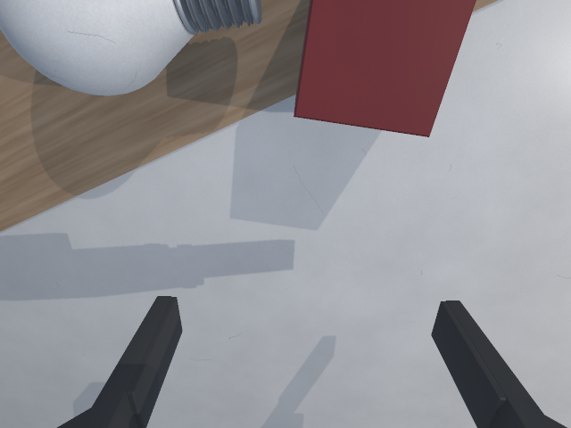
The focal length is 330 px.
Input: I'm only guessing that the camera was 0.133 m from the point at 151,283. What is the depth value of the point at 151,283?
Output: Depth: 0.215 m.
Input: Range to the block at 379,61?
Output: 0.105 m, roughly.
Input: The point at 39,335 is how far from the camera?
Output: 0.242 m.
